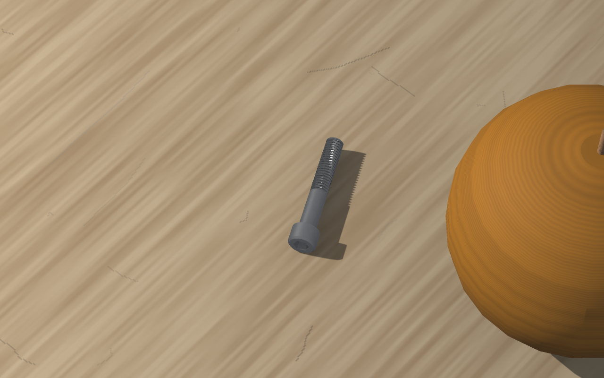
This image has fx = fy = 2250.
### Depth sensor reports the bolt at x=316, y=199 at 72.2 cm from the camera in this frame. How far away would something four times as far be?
288.8 cm

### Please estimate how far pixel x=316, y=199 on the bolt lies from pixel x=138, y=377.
approx. 8.3 cm

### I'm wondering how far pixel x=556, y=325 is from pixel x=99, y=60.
approx. 19.4 cm

